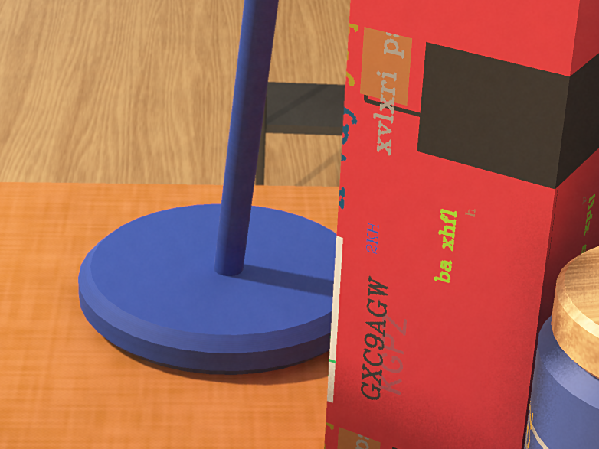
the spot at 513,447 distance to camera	477 mm
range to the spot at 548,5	414 mm
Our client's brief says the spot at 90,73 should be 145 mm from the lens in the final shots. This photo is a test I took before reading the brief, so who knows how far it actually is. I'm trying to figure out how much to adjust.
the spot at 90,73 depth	3098 mm
